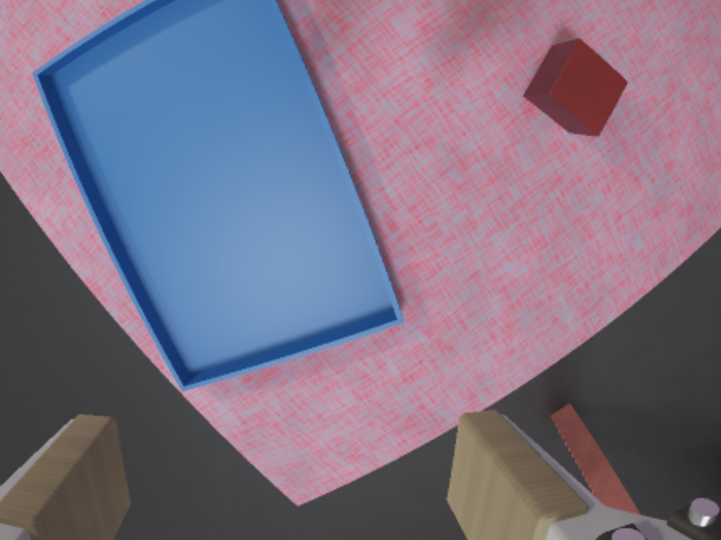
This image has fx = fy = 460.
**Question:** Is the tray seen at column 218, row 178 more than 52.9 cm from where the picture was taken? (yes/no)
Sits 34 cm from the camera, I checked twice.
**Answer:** No

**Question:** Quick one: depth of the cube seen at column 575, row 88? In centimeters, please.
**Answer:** The depth is 28.3 cm.

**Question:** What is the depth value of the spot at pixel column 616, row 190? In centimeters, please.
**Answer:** Depth: 35.8 cm.

